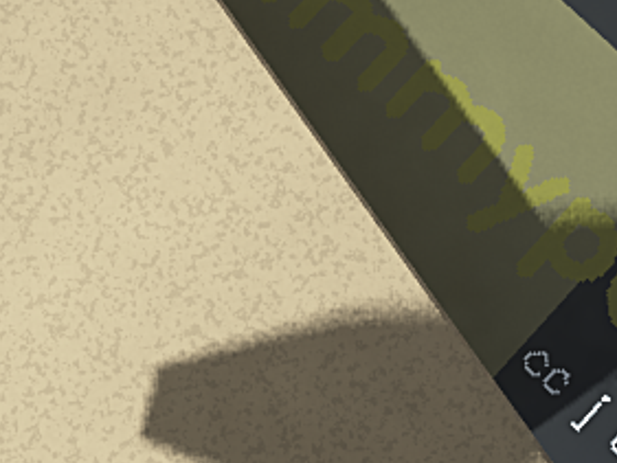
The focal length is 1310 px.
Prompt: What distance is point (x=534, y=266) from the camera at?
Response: About 21.3 cm.

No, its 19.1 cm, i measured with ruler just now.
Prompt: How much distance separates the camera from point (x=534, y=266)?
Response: 19.1 cm.

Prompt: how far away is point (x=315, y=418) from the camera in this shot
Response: About 15.6 cm.

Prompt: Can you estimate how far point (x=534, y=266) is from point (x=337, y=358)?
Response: About 4.6 cm.

